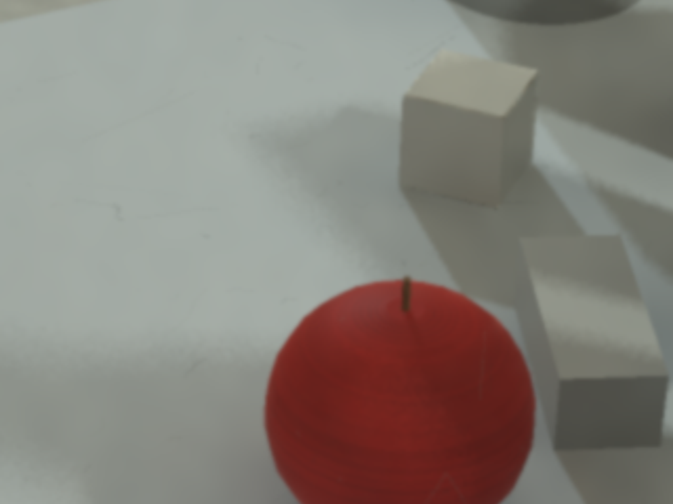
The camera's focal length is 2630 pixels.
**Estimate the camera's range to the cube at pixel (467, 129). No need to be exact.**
Roughly 90 cm from the viewpoint.

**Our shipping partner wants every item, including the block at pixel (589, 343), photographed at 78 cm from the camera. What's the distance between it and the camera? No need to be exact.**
Estimated at 80 cm.

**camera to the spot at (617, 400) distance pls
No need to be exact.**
I'd estimate 79 cm.

